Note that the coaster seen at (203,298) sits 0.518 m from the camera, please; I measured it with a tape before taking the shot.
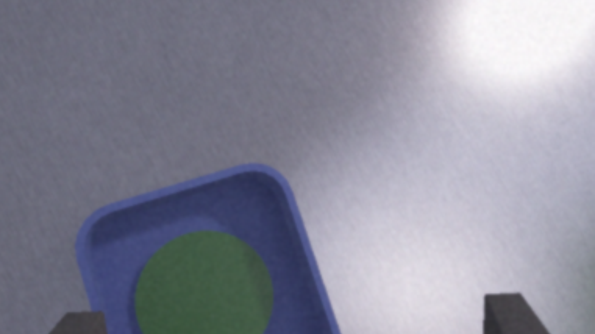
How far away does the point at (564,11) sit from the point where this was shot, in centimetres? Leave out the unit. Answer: 62.9
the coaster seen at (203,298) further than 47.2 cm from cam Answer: Yes.
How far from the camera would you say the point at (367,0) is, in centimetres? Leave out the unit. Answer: 59.8
